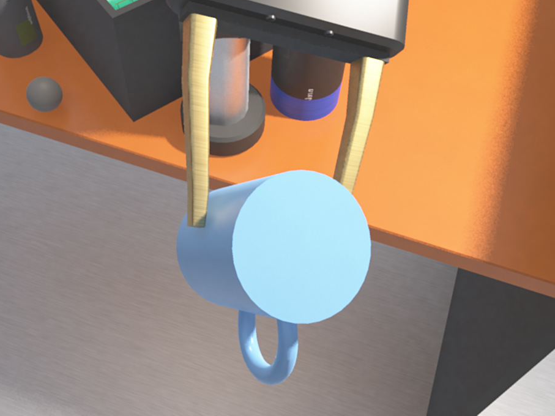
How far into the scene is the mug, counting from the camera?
309 millimeters.
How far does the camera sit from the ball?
810 millimeters.
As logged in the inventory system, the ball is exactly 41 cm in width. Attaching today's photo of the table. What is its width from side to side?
That 41 cm doesn't fit this picture. I'd estimate 41 millimeters.
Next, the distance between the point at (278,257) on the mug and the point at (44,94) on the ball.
584 millimeters.
